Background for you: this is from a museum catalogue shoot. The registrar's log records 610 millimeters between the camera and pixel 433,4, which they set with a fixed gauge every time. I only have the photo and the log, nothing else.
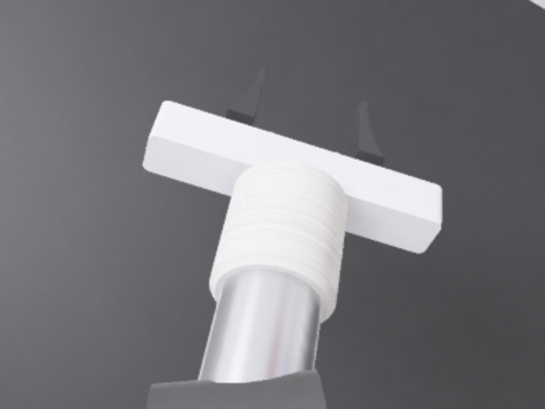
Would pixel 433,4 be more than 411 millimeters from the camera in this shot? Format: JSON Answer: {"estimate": true}
